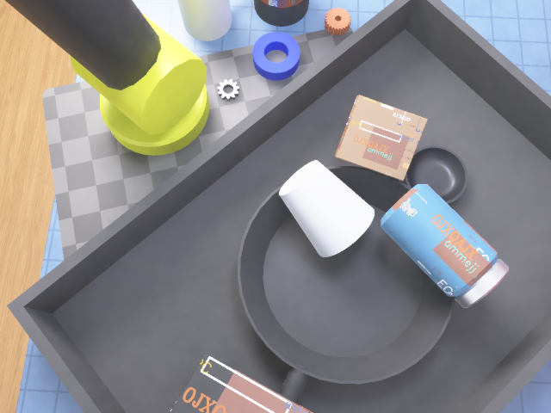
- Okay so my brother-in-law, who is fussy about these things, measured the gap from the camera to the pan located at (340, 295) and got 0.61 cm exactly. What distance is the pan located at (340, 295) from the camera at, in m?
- I think there's been a mix-up: it looks like 0.609 m, not 0.61 cm.
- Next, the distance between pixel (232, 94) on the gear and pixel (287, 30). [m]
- 0.124 m.
